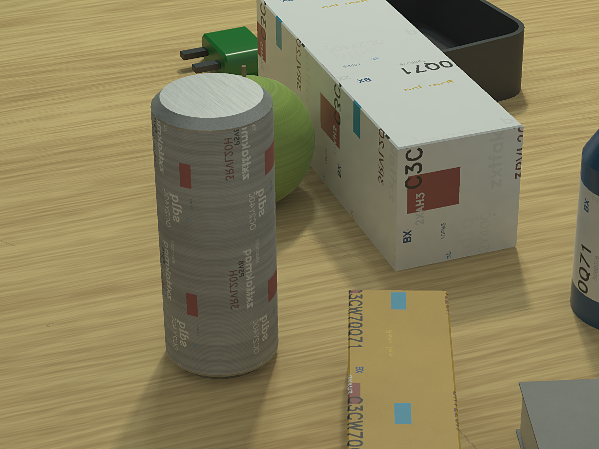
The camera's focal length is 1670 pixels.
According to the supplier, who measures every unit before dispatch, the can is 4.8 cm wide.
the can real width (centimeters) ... 4.8
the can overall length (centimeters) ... 12.9
